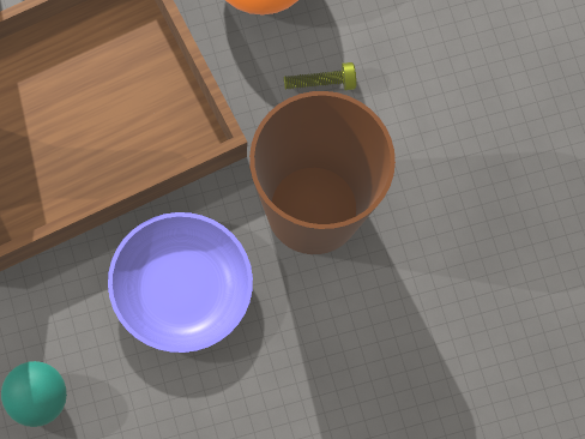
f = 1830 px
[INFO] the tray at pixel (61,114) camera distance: 127cm.
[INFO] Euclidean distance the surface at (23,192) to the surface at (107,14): 14cm.
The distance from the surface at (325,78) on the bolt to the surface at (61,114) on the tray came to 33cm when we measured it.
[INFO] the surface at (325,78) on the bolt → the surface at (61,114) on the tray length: 33cm.
